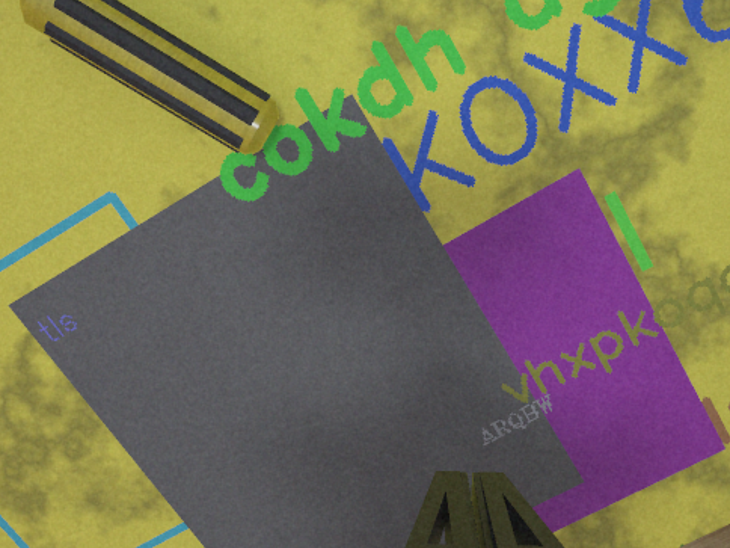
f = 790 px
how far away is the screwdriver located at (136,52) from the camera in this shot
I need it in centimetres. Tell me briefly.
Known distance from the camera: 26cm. The camera depth at the screwdriver located at (136,52) is 26cm.
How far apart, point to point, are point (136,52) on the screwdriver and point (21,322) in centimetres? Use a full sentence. The Euclidean distance from point (136,52) on the screwdriver to point (21,322) measures 13cm.
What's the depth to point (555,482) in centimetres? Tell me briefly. The camera depth at point (555,482) is 34cm.
